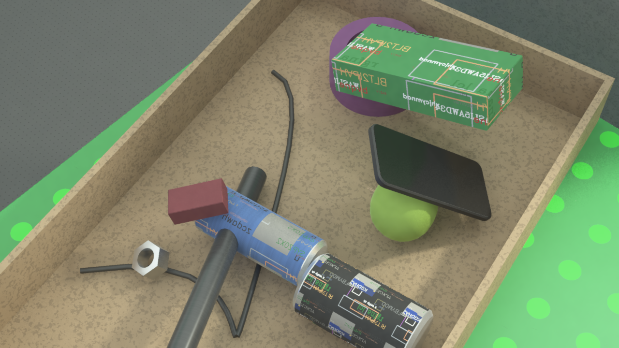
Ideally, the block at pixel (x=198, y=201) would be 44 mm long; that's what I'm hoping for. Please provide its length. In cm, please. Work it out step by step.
Depth ~ 89.6 cm
Endpoints: (168, 207), (227, 195)
Size in the image = sqrt((227 - 168)**2 + (207 - 195)**2) = 60 px
Focal length ~ 910 px
Physical size = depth * size in the image / focal length = 89.6 * 60 / 910 = 5.9 cm
